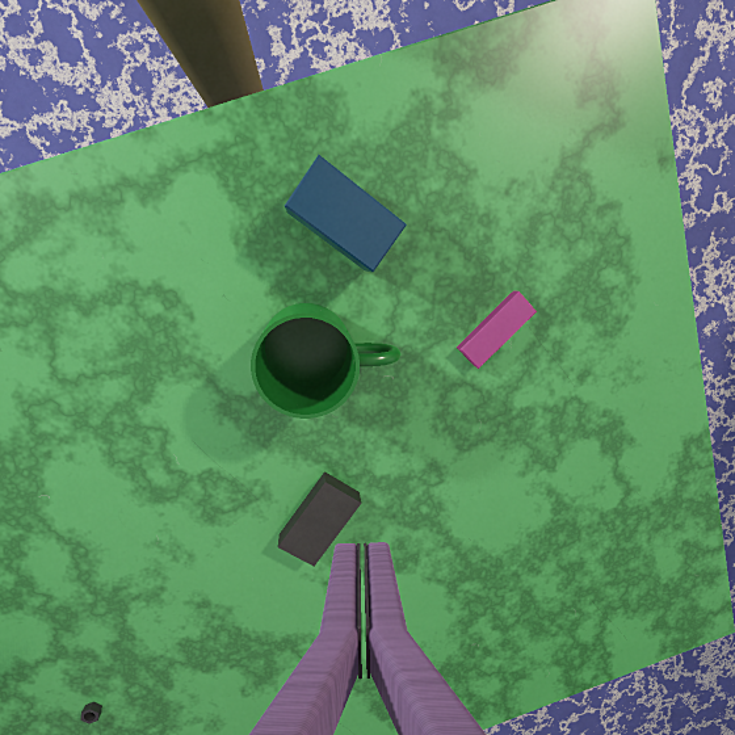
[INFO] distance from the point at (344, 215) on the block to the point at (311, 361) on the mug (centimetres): 13.1
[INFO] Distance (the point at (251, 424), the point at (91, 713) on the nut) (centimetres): 34.8
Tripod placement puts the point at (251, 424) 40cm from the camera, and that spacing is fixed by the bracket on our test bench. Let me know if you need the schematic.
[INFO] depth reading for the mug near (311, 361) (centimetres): 39
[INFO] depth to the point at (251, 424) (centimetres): 40
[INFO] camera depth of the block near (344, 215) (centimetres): 32
